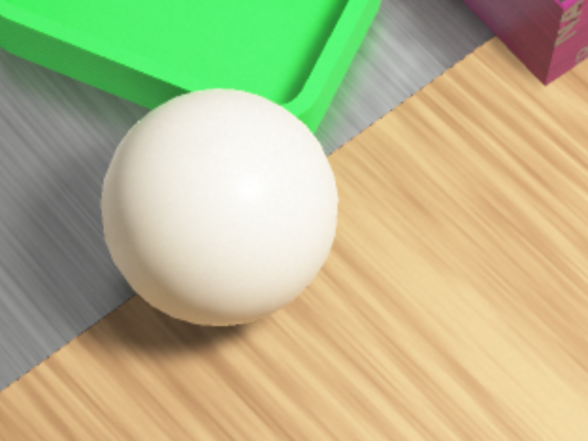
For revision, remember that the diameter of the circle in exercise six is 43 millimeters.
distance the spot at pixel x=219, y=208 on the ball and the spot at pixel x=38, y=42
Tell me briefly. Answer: Around 113 millimeters, point to point.
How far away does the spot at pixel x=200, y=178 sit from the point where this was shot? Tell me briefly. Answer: Approximately 555 millimeters.
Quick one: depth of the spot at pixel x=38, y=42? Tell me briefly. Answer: Approximately 636 millimeters.
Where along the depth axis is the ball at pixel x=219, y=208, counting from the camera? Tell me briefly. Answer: Somewhere near 554 millimeters.
